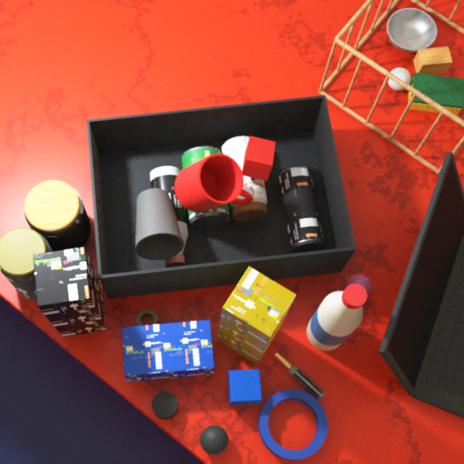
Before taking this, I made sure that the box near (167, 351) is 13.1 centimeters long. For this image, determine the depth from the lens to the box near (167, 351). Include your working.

Real span = 13.1 cm (as stated)
Opposite edges: (123, 354), (211, 347)
Span in the image = sqrt((211 - 123)^2 + (354 - 347)^2) = 88 px
Focal length: about 740 px
Depth = focal length * real span / span in the image = 740 * 13.1 / 88 = 110.2 cm
